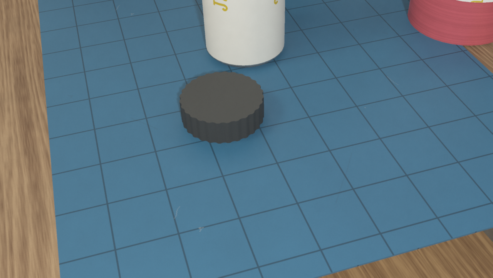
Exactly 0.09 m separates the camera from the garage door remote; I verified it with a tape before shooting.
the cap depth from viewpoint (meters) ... 0.41
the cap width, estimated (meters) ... 0.06
